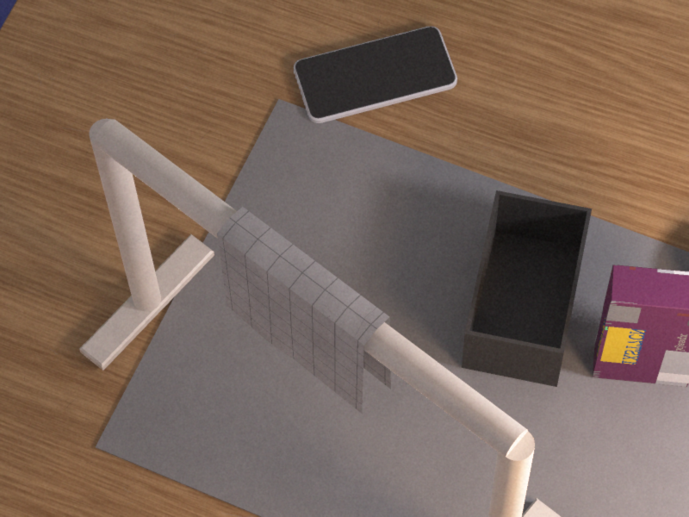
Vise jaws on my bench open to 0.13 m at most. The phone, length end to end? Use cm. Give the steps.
Depth ~ 204.2 cm
Endpoints: (301, 93), (447, 55)
Apparent size = sqrt((447 - 301)**2 + (93 - 55)**2) = 151 px
Focal length ~ 1990 px
Physical size = depth * apparent size / focal length = 204.2 * 151 / 1990 = 15.5 cm
